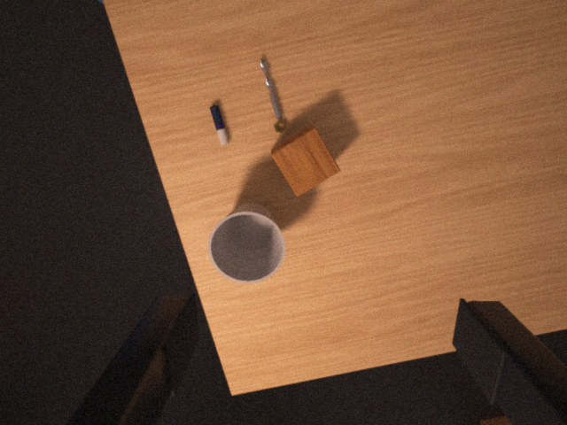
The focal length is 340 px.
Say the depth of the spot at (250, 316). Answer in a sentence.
The distance between the lens and the spot at (250, 316) is 48 cm.
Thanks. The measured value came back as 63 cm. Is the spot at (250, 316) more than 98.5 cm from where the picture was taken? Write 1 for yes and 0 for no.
0
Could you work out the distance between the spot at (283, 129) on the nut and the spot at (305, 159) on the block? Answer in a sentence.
The spot at (283, 129) on the nut and the spot at (305, 159) on the block are 7.9 cm apart.
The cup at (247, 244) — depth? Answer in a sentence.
The camera is separated from the cup at (247, 244) by 58 cm.
